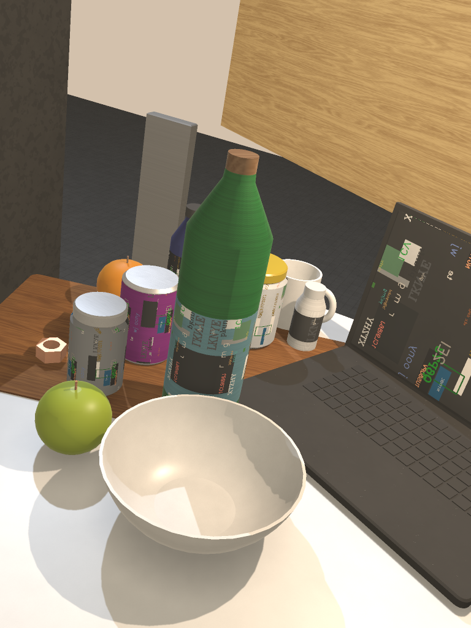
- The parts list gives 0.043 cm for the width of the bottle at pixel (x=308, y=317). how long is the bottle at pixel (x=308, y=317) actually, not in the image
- 0.101m.
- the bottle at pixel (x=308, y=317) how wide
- That 0.043 cm doesn't fit this picture. I'd estimate 0.043m.
